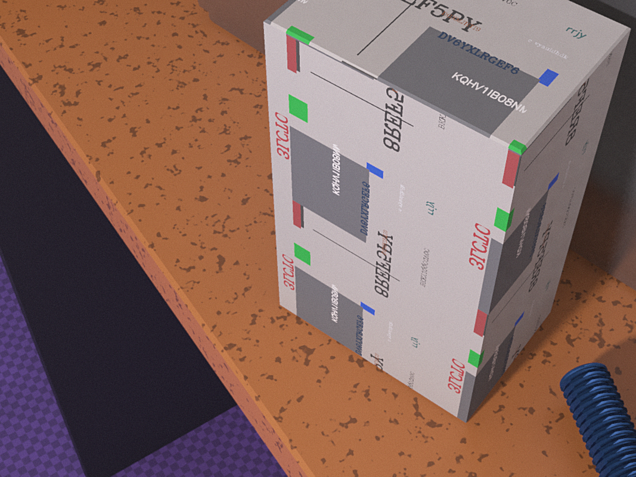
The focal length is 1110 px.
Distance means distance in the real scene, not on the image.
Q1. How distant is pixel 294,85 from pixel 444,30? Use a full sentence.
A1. Measured in 3D, the distance from pixel 444,30 to pixel 294,85 is 5.1 centimeters.

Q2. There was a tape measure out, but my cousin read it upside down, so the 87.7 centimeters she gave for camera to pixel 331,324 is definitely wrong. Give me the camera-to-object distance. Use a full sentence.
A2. The scene depth at pixel 331,324 is 45.1 centimeters.

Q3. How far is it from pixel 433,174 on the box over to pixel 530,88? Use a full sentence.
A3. The Euclidean distance from pixel 433,174 on the box to pixel 530,88 measures 4 centimeters.

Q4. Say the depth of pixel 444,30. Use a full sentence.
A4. Measured from the camera, pixel 444,30 is 34.2 centimeters away.

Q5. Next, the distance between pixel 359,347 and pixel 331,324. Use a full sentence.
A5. The vector from pixel 359,347 to pixel 331,324 has a length of 1.4 centimeters.

